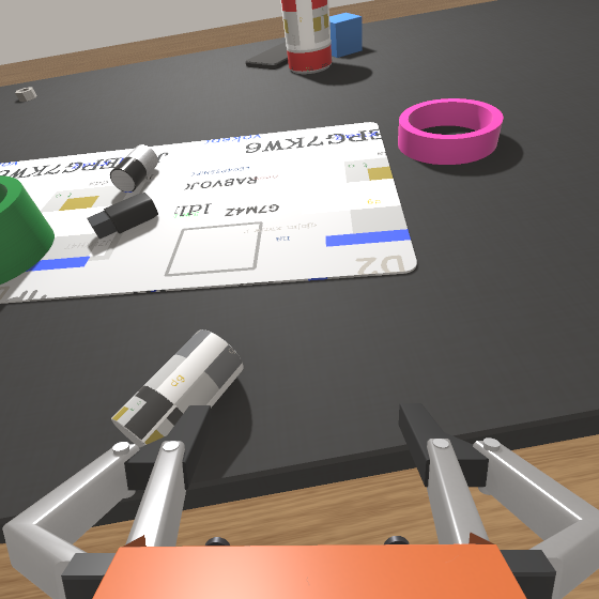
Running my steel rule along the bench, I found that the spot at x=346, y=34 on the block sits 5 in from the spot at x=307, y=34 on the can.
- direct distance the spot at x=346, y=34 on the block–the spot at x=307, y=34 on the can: 5 in
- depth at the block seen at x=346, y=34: 32.4 in
